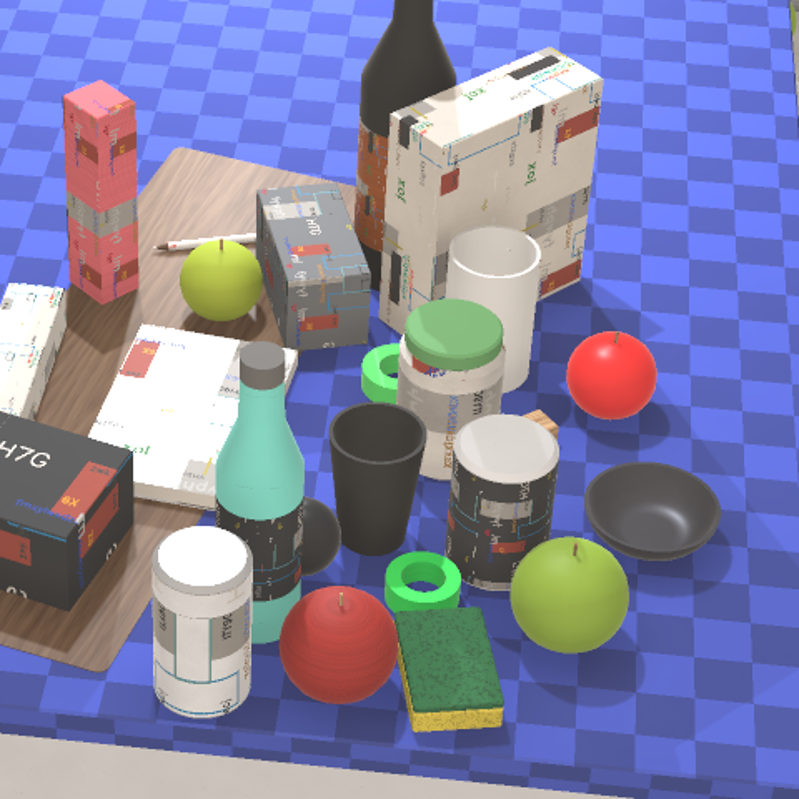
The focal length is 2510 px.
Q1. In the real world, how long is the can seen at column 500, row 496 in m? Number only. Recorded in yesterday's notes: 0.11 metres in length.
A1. 0.11

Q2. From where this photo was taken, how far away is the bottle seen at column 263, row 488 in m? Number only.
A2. 1.45

